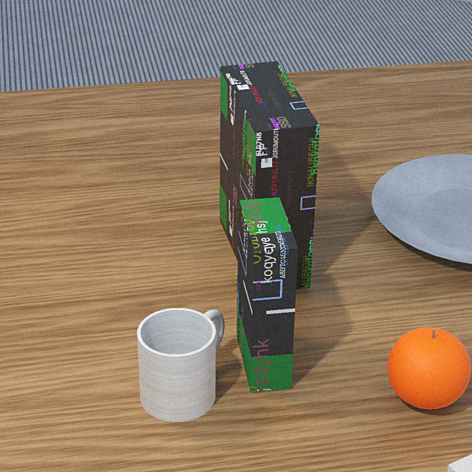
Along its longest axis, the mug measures 10.6 cm.
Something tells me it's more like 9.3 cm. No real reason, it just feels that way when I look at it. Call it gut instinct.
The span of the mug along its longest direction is 10.6 cm.
